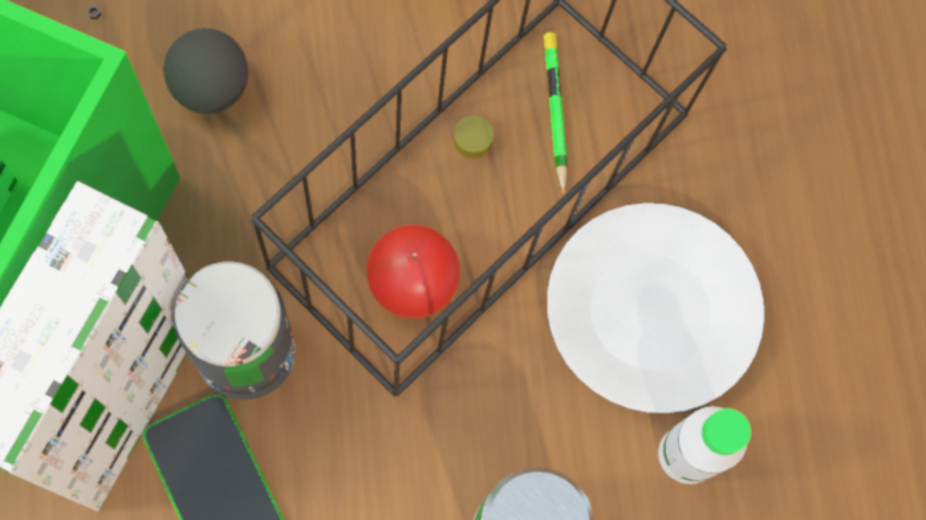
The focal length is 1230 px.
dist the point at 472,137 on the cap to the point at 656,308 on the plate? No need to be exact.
My estimate is 8 inches.
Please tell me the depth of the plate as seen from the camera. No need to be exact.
38 inches.
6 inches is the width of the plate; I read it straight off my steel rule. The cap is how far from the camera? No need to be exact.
The depth is 36 inches.
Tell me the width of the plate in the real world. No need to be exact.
6 inches, as you mentioned.
